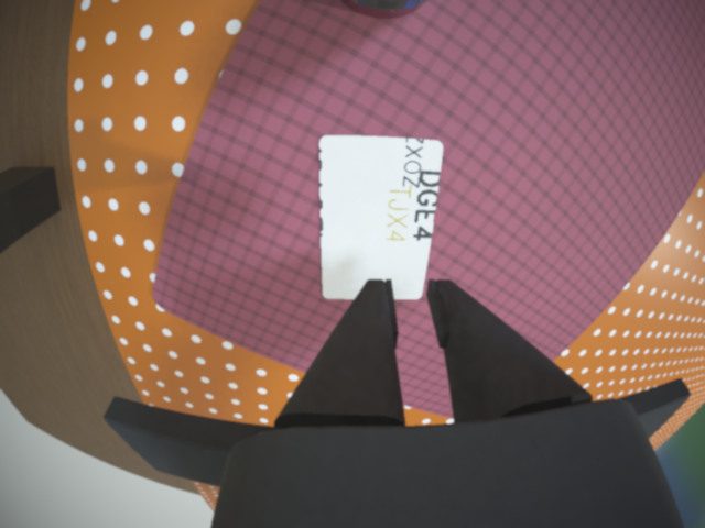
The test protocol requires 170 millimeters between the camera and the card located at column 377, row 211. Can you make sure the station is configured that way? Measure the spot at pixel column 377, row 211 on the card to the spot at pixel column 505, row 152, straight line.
68 millimeters
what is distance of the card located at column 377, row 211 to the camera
147 millimeters
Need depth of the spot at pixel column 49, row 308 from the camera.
1423 millimeters
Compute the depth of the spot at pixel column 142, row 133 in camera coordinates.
125 millimeters
